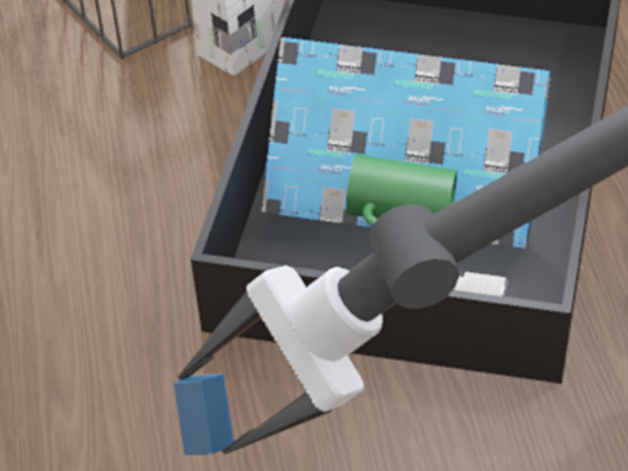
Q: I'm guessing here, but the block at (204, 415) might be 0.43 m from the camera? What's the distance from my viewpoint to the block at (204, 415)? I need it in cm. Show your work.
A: Real size ~ 4.5 cm
Edge pixels: (180, 418), (228, 411)
Size in the image = sqrt((228 - 180)**2 + (418 - 411)**2) = 49 px
Focal length ~ 1640 px
Depth = focal length * real size / size in the image = 1640 * 4.5 / 49 = 150.6 cm
